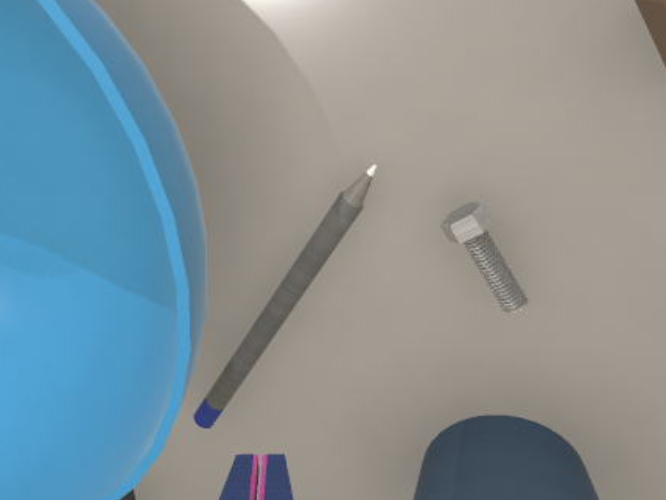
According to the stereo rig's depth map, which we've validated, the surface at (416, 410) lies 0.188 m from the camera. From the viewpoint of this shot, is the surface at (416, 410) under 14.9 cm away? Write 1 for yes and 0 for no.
0

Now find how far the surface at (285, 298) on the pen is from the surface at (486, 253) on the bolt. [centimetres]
5.7

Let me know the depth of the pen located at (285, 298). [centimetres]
17.3

